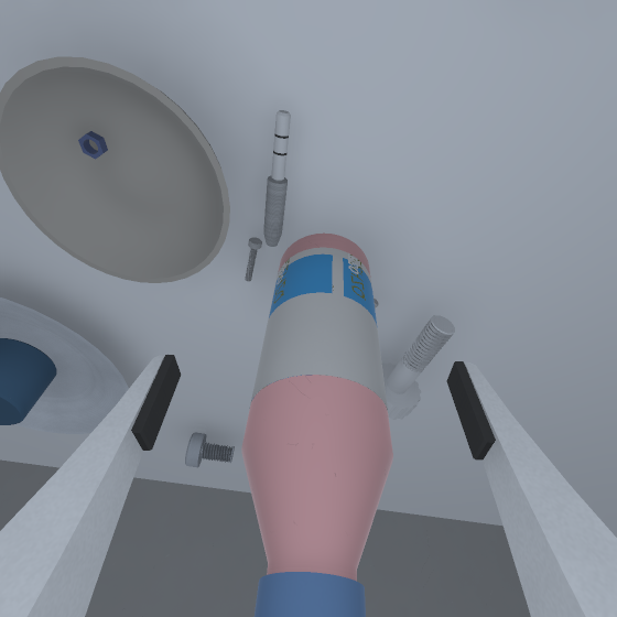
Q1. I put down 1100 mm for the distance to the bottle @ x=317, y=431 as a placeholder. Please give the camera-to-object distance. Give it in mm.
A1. 109 mm

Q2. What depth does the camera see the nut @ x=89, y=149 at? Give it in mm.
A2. 167 mm

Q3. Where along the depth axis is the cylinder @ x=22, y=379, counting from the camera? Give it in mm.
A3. 254 mm

